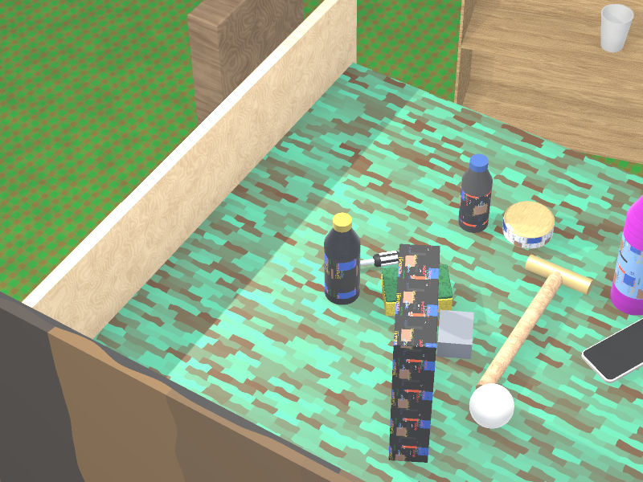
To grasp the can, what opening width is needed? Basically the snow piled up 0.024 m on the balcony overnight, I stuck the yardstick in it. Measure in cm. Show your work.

Depth ≈ 242.9 cm
Edge pixels: (503, 220), (553, 229)
Span in the image = √((553 − 503)² + (229 − 220)²) = 51 px
Focal length ≈ 1460 px
Actual span = depth × span in the image ÷ focal length = 242.9 × 51 ÷ 1460 = 8.5 cm
